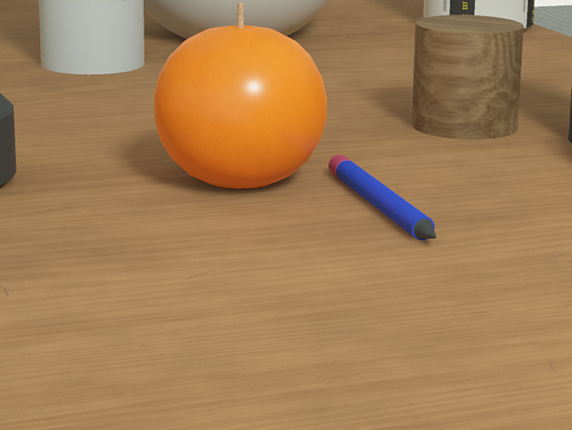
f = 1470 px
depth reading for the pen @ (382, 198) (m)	0.578
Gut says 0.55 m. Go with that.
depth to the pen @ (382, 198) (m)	0.578
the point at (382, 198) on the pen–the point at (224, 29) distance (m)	0.097
